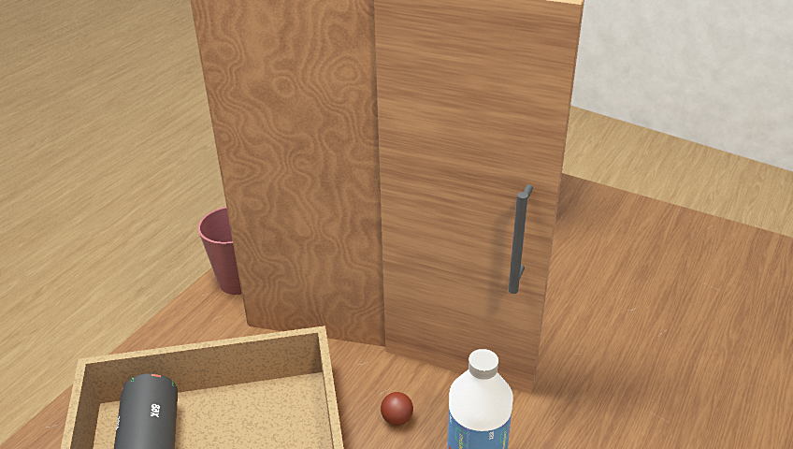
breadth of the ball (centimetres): 3.8
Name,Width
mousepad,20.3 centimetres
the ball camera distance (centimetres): 93.9
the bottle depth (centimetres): 81.2
